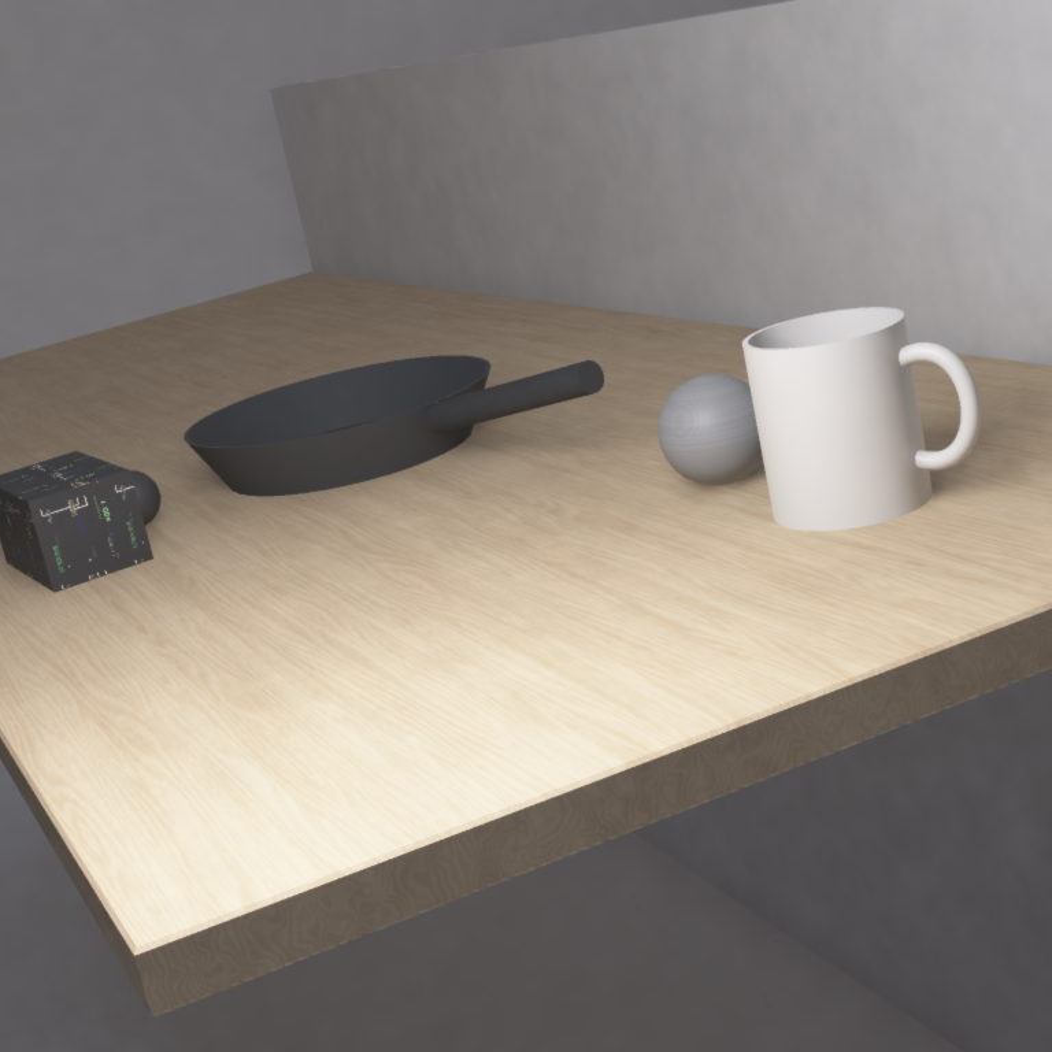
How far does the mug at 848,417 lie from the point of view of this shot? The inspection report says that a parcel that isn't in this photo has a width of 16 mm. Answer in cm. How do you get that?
Real span: about 11.3 cm
Opposite edges: (760, 434), (978, 394)
Apparent span = sqrt((978 - 760)^2 + (434 - 394)^2) = 222 px
Focal length: about 1890 px
Depth = focal length * real span / apparent span = 1890 * 11.3 / 222 = 96.2 cm
